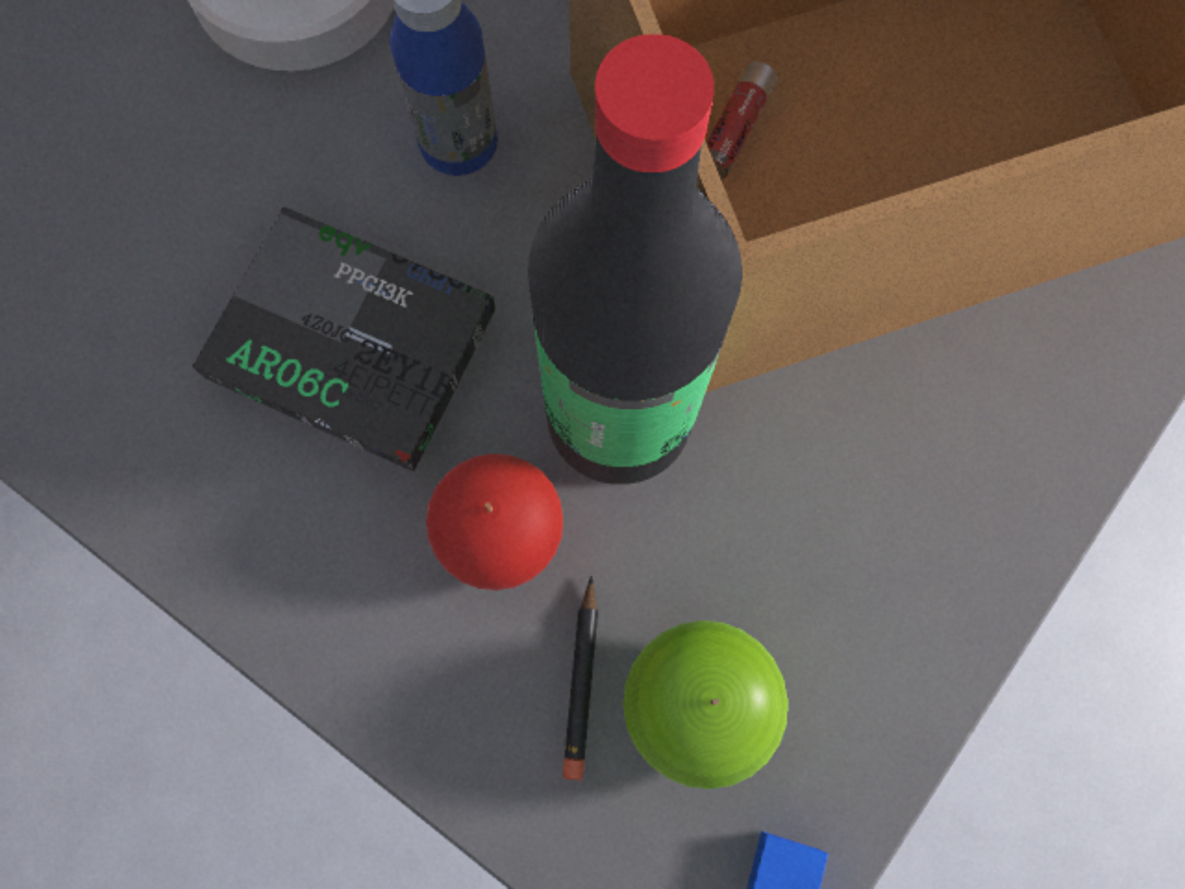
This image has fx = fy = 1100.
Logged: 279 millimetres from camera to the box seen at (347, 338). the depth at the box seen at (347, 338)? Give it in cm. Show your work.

Distance from the camera ≈ 27.9 cm (from the question)
So the depth is 27.9 cm.
